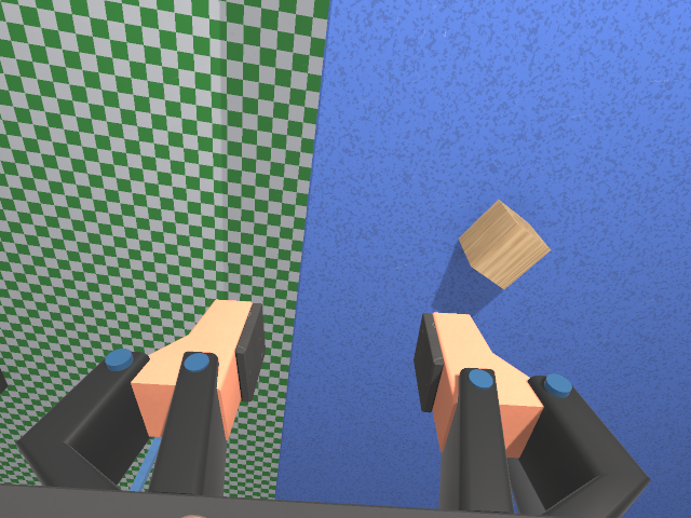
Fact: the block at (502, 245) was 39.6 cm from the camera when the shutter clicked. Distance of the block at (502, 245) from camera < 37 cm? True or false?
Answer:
false
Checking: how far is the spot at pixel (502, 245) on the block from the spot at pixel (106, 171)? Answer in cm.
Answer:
149.2 cm
